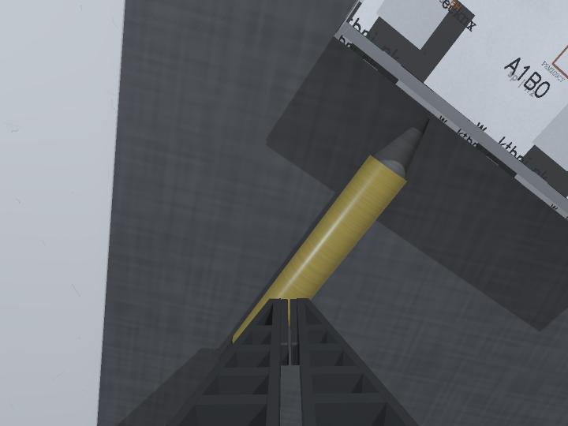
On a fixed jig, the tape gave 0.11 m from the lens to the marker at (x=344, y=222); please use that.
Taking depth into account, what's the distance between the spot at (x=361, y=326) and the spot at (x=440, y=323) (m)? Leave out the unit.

0.032

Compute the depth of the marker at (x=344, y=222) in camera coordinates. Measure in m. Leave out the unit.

0.11

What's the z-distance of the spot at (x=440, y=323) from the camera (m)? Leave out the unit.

0.14

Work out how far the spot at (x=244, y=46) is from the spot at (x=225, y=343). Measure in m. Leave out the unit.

0.115

